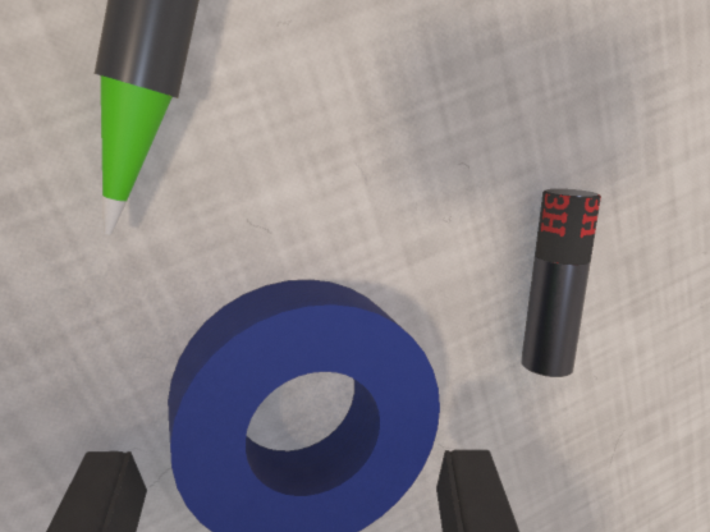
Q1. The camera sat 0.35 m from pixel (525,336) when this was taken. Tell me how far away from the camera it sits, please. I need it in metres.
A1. It's 0.35 m away.

